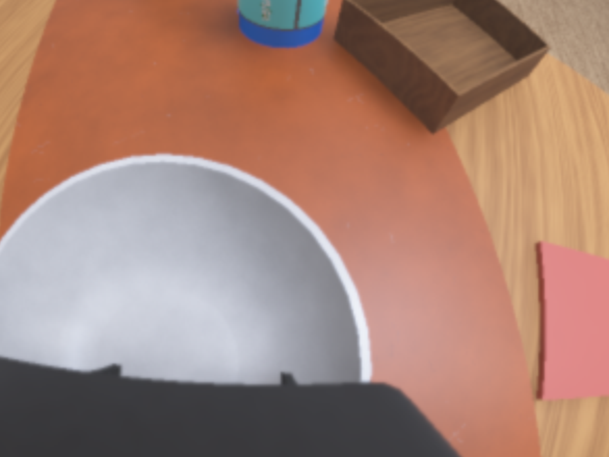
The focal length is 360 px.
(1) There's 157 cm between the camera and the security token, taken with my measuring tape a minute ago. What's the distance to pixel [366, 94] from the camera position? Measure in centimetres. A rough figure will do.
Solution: around 21 cm
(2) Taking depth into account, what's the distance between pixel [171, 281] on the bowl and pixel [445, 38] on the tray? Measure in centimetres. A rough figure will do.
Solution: around 26 cm
